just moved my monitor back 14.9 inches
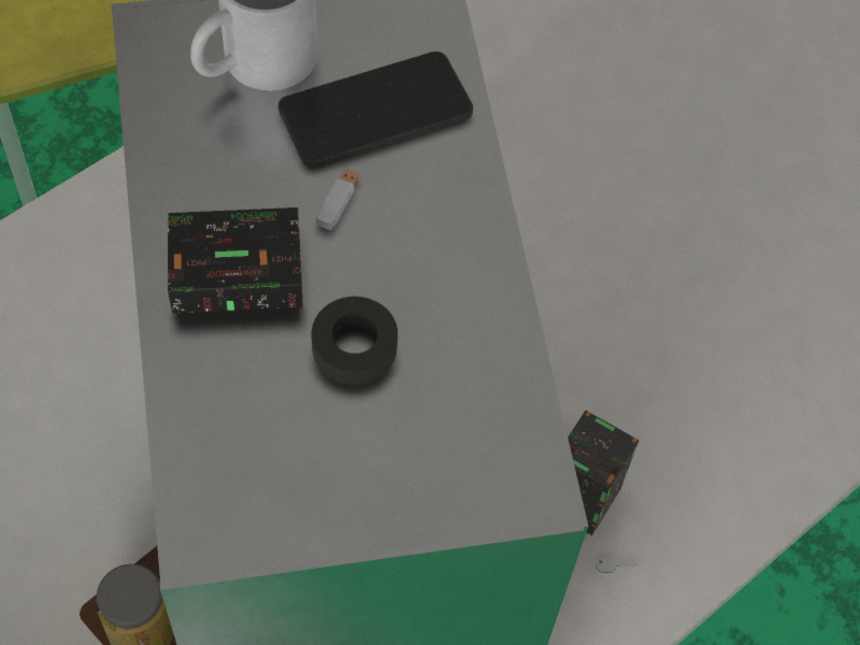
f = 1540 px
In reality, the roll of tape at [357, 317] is 2.3 inches wide.
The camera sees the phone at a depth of 47.1 inches.
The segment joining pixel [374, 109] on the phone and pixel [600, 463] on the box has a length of 21.8 inches.
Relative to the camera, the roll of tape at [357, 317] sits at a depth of 43.1 inches.
